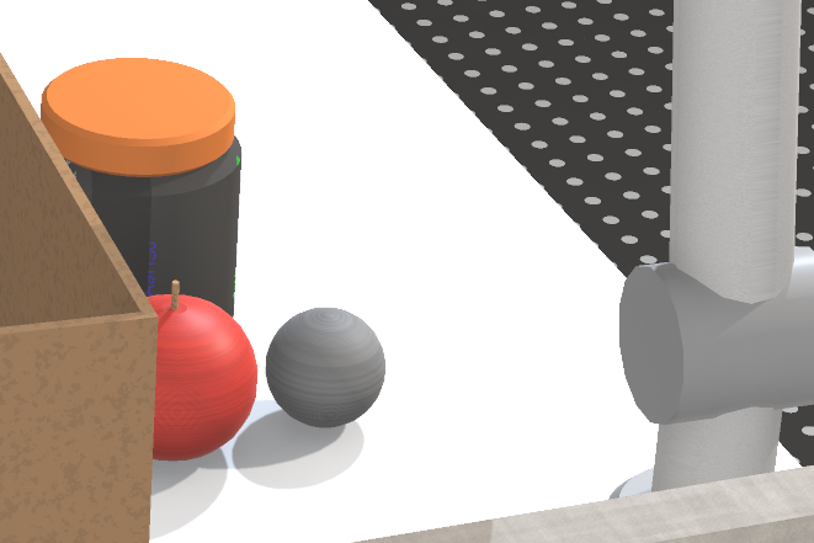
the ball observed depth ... 1.52 m.
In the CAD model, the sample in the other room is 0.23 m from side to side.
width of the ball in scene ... 0.04 m.
